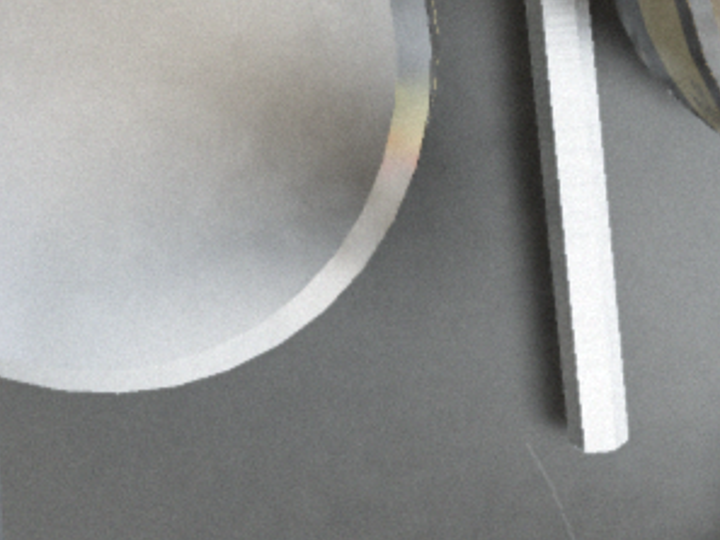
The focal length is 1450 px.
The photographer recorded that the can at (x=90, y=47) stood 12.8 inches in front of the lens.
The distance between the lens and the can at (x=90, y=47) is 12.8 inches.
